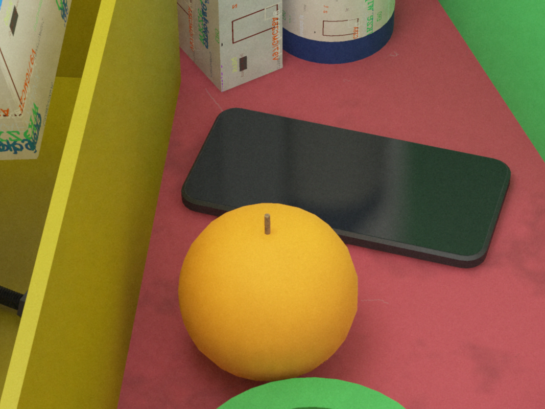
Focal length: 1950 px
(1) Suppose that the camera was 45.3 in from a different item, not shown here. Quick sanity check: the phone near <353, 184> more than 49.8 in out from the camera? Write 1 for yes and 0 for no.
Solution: 0
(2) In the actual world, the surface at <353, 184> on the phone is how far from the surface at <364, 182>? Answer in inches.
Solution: 0.2 in
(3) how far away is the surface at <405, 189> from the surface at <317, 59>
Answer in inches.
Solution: 4.4 in
